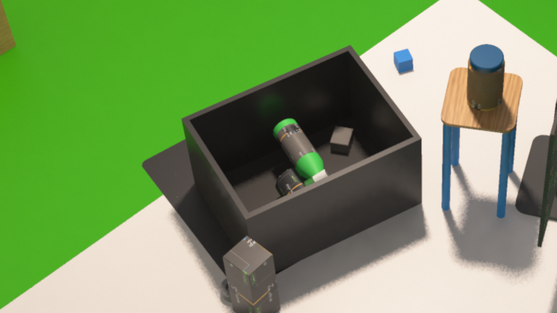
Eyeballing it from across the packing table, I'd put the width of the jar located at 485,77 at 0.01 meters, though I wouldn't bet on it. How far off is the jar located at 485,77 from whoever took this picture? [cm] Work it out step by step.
True size: about 7.0 cm
Edge pixels: (467, 76), (503, 78)
Size in pixels = sqrt((503 - 467)^2 + (78 - 76)^2) = 36 px
Focal length: about 1460 px
Distance from the camera = focal length * true size / size in pixels = 1460 * 7.0 / 36 = 283.9 cm
